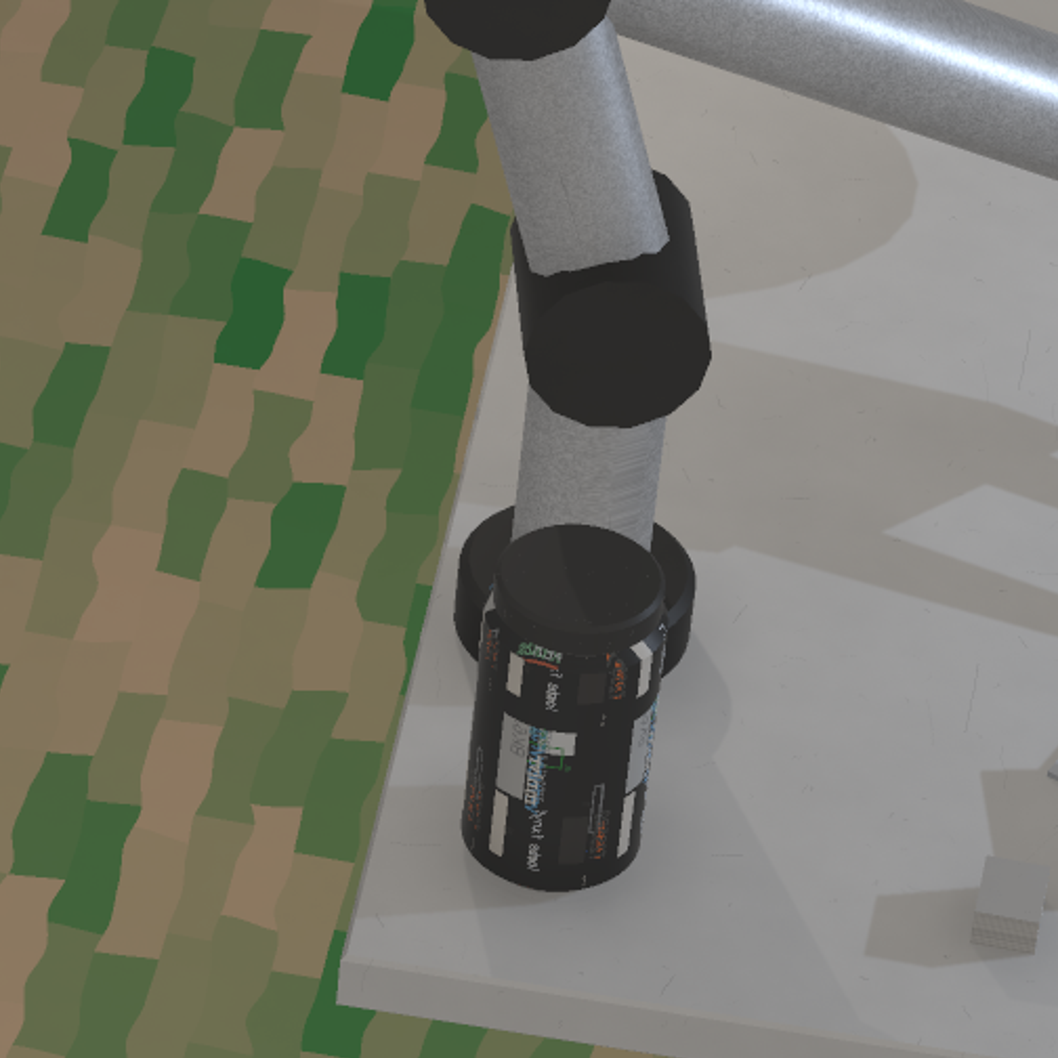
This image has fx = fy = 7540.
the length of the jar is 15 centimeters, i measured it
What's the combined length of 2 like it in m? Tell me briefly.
That would be 0.3 metres.

